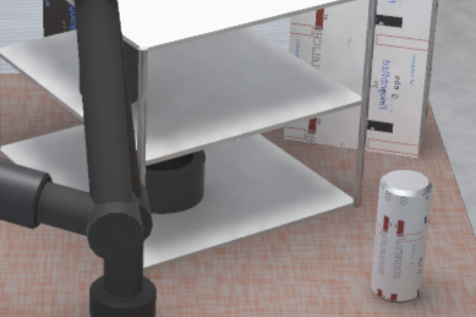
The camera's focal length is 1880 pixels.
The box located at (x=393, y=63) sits 220 centimeters from the camera.
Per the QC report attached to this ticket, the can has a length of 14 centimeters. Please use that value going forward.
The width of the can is 5 centimeters.
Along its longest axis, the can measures 14 centimeters.
